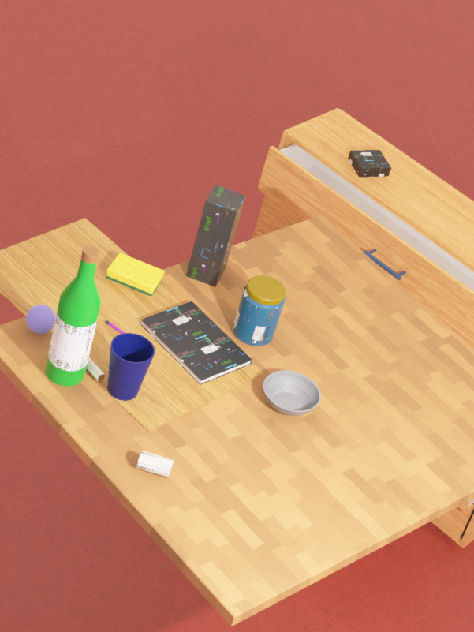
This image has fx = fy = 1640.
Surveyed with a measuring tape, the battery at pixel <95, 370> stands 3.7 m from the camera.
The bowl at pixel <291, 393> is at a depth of 3.82 m.
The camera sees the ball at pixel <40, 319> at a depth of 3.74 m.
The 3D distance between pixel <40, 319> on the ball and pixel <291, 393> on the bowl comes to 0.6 m.
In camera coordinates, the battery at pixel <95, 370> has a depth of 3.7 m.
